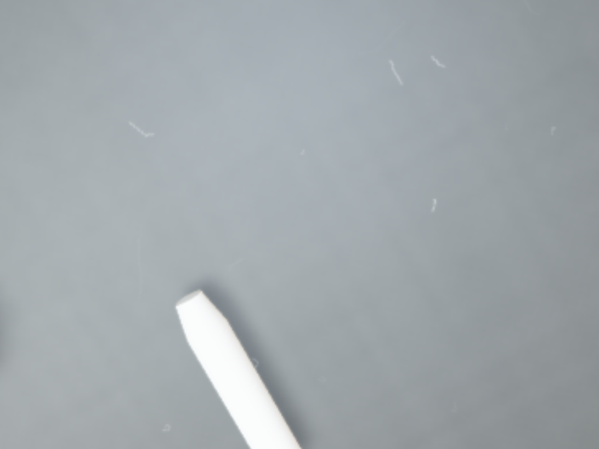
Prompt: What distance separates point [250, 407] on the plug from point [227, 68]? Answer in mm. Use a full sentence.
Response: The distance from point [250, 407] on the plug to point [227, 68] is 61mm.

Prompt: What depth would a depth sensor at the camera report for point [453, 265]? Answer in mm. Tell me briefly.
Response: Point [453, 265] sits 197mm from the camera.

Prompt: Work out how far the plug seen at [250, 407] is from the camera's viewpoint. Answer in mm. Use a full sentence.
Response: The camera sees the plug seen at [250, 407] at a depth of 195mm.

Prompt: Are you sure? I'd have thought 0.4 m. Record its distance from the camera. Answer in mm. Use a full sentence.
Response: The camera is separated from the plug seen at [250, 407] by 195mm.

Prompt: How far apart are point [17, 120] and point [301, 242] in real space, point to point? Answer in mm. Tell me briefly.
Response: The Euclidean distance from point [17, 120] to point [301, 242] measures 56mm.

